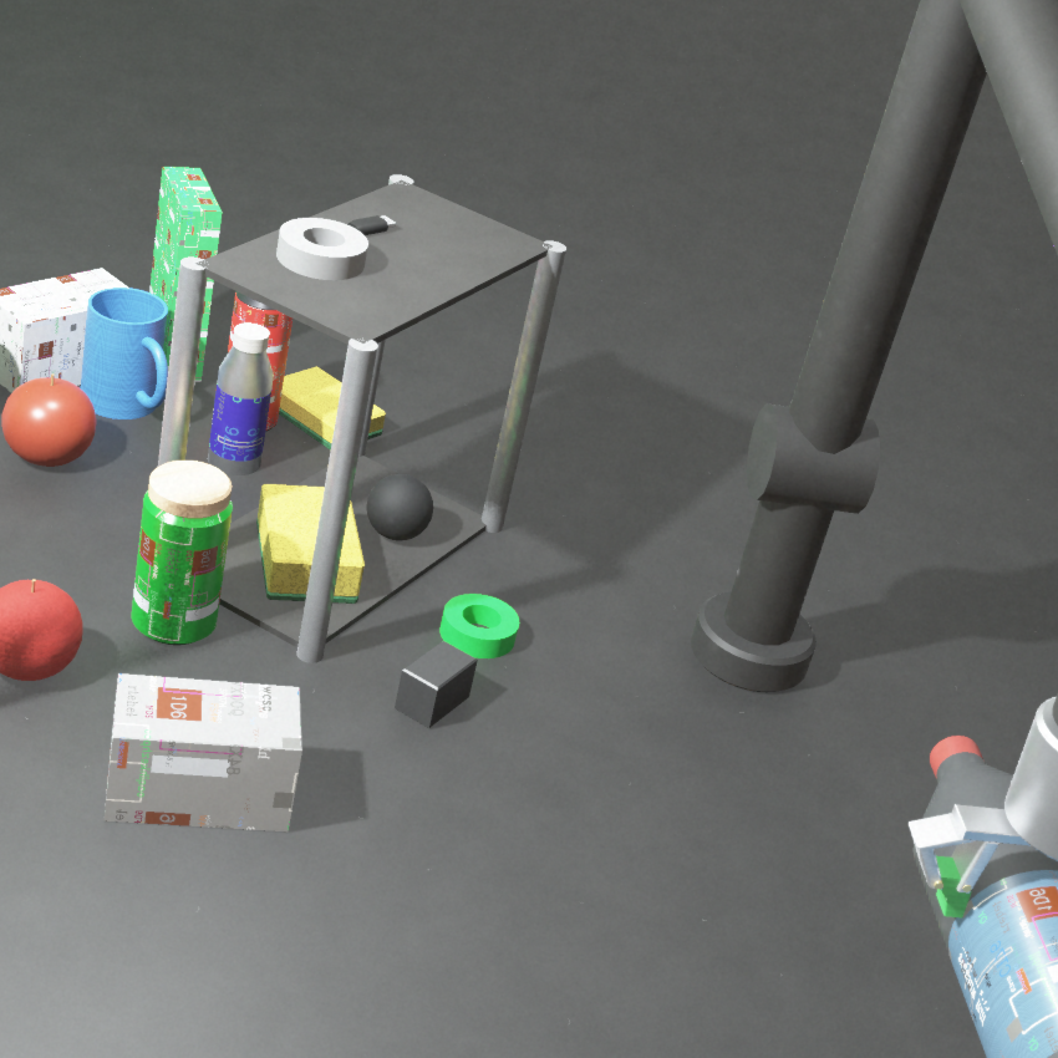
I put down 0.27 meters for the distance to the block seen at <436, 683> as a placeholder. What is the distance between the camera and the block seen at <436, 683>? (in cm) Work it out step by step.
Actual size ≈ 4.7 cm
Opposite edges: (417, 659), (455, 708)
Size in pixels = √((455 − 417)² + (708 − 659)²) = 62 px
Focal length ≈ 1870 px
Depth = focal length × actual size / size in pixels = 1870 × 4.7 / 62 = 141.8 cm
